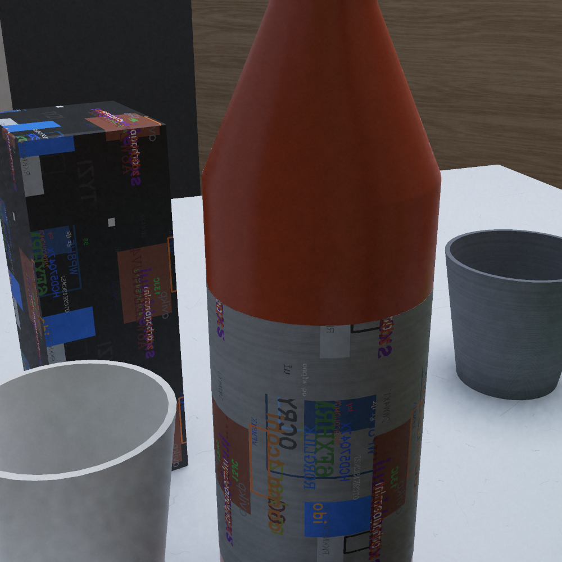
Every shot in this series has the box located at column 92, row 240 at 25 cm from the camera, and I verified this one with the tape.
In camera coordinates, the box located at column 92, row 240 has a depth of 25 cm.
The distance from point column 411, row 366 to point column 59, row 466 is 12.2 cm.
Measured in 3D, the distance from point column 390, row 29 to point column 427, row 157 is 188.9 cm.
